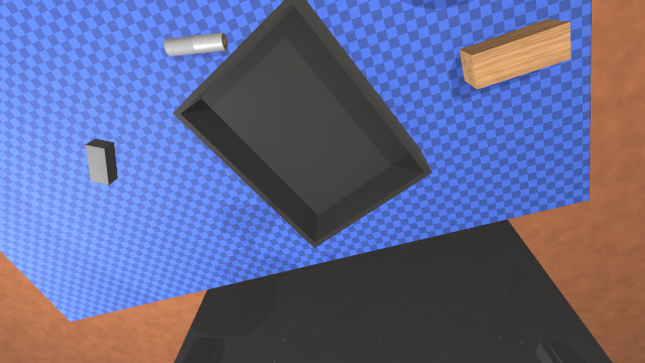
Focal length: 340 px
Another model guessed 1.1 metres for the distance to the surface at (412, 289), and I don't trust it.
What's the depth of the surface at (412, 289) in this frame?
Approx. 0.8 metres
